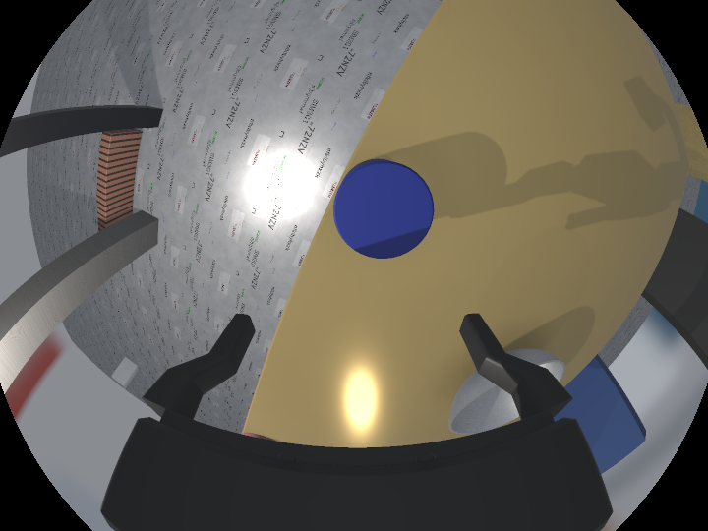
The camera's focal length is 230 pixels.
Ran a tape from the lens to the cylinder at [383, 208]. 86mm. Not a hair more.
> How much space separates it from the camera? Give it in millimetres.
86
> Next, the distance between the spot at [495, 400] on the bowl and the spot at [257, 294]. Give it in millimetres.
883
